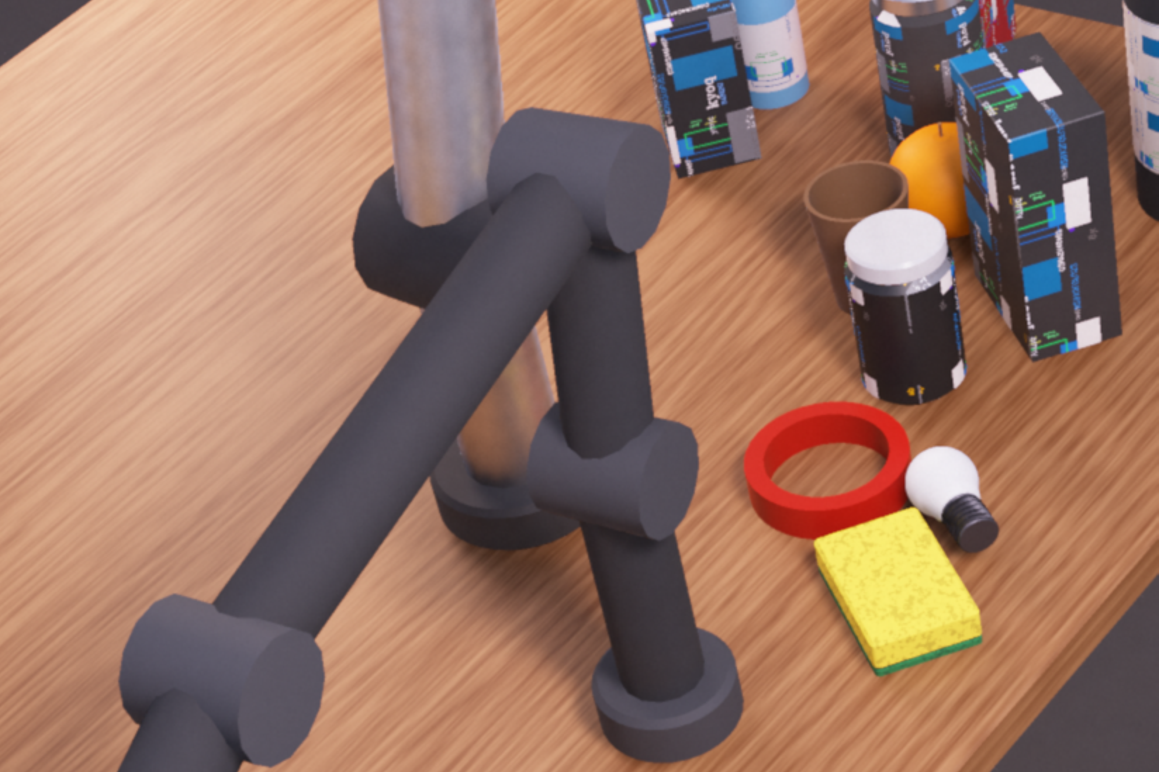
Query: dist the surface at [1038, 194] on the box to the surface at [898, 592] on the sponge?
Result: That's roughly 0.3 meters.
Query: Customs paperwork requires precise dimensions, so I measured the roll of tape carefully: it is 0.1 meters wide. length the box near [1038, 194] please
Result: 0.2 meters.
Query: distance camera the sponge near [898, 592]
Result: The depth is 1.5 meters.
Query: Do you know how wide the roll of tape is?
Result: I'll go with the given 0.1 meters.
